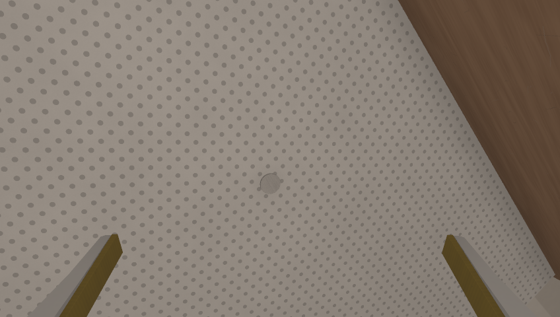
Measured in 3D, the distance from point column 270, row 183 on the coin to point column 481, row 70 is 199 millimetres.
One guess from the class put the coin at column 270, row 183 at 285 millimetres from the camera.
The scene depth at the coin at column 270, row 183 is 304 millimetres.
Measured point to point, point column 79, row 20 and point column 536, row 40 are 303 millimetres apart.
